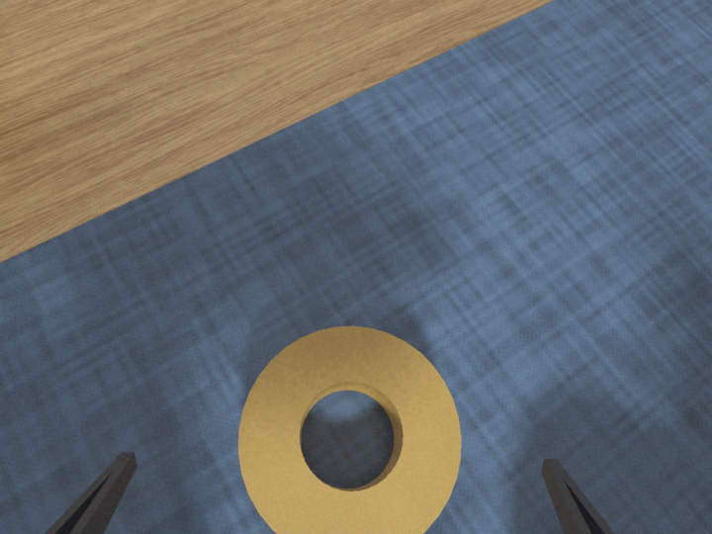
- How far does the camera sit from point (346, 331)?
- 163 mm
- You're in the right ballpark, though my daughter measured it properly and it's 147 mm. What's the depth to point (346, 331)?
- 147 mm
